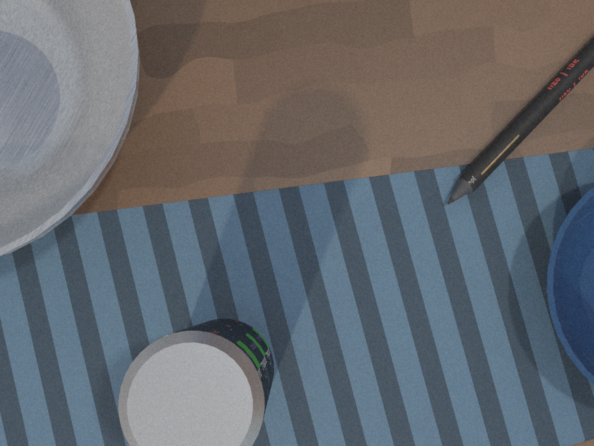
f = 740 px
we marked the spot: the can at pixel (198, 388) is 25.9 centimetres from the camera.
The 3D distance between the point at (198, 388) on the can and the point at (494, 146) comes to 21.3 centimetres.
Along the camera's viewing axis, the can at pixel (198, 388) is 25.9 centimetres out.
